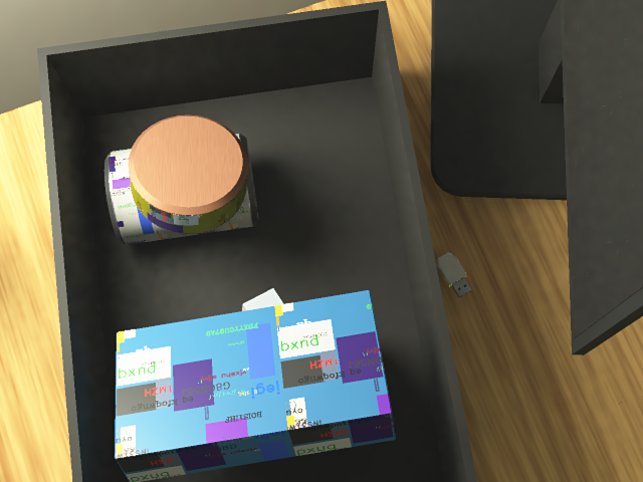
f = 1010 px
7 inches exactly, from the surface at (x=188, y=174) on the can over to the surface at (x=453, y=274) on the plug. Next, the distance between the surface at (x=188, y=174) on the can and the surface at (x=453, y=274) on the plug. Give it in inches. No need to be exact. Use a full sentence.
The direct distance between the surface at (x=188, y=174) on the can and the surface at (x=453, y=274) on the plug works out to 7 inches.
